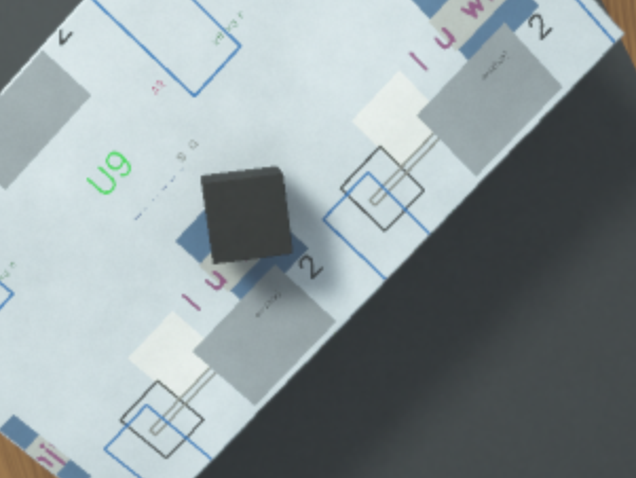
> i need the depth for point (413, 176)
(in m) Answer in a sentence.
The camera sees point (413, 176) at a depth of 0.358m.
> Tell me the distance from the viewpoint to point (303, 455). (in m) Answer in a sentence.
Along the camera's viewing axis, point (303, 455) is 0.447m out.
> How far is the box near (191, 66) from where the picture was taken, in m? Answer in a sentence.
Along the camera's viewing axis, the box near (191, 66) is 0.343m out.
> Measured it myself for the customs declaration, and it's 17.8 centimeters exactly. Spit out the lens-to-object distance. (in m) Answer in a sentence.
Along the camera's viewing axis, the box near (191, 66) is 0.178m out.
